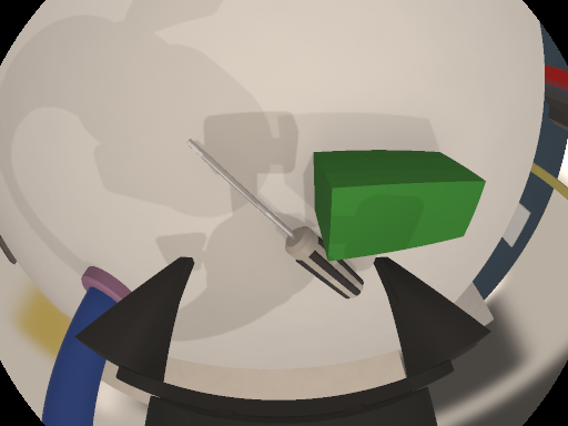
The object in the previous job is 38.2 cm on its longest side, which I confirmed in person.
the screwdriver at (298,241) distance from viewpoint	11 cm
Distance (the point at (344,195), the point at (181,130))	8.6 cm
